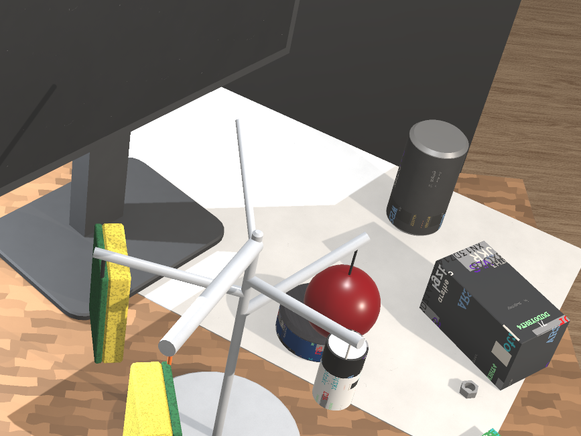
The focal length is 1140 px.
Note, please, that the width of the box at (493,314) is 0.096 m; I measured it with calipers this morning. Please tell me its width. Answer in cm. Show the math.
True size ≈ 9.6 cm, as given
So the width is 9.6 cm.
